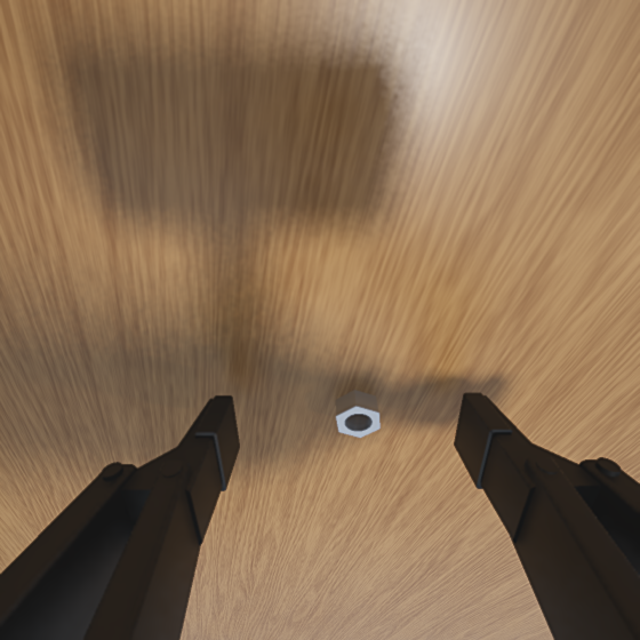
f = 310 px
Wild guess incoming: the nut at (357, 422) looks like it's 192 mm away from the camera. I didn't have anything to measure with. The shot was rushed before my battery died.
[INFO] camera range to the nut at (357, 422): 123 mm
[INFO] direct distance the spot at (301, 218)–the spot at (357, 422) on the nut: 82 mm
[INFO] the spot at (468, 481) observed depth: 154 mm
